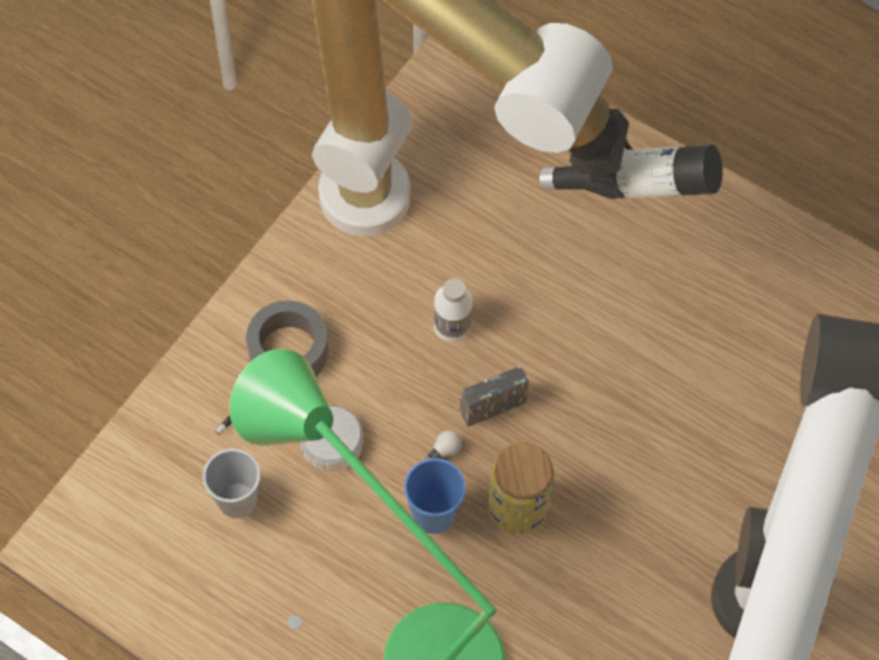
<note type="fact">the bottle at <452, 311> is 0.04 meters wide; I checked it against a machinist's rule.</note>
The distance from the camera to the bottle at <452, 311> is 1.87 meters.
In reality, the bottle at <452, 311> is 0.04 meters wide.
